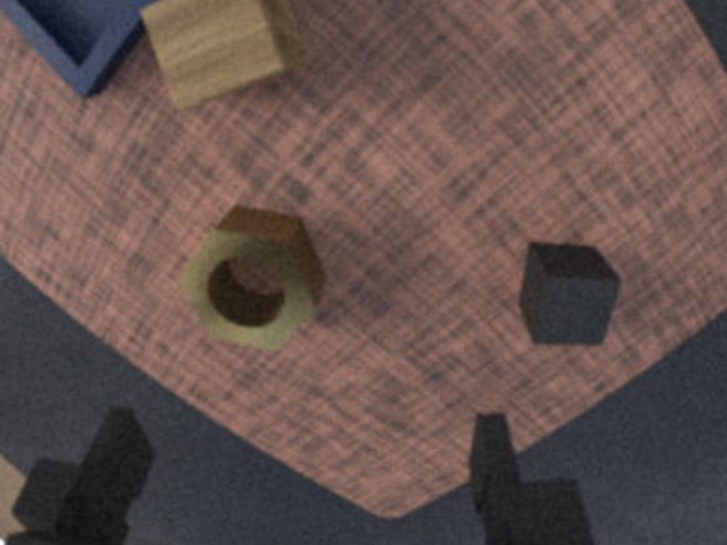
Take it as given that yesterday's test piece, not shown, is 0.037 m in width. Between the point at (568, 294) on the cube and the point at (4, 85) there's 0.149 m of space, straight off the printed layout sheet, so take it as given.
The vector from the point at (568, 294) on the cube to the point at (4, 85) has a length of 0.149 m.
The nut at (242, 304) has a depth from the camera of 0.109 m.
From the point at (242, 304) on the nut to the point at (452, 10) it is 0.081 m.
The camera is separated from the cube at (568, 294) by 0.089 m.
